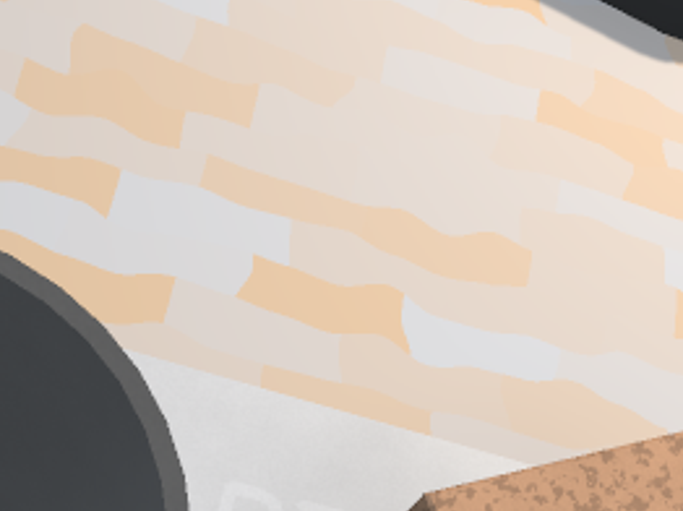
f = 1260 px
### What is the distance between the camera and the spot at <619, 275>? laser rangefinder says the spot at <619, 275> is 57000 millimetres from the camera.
It looks closer to 323 millimetres, so I'd double-check that 57000 millimetres.

